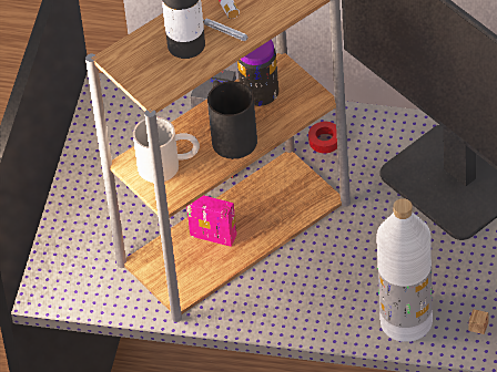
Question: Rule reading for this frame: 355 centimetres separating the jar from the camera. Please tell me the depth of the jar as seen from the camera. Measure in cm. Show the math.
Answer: Depth = 355.0 cm (your figure)
There's nothing to calculate: the depth is 355.0 cm.
